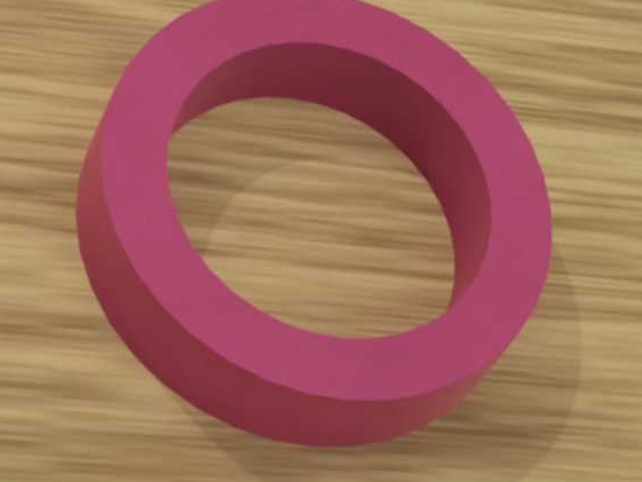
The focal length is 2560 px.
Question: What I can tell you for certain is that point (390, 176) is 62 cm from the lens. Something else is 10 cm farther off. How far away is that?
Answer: That would be 72 cm.

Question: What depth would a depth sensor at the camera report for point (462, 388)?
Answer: The camera sees point (462, 388) at a depth of 57.9 cm.

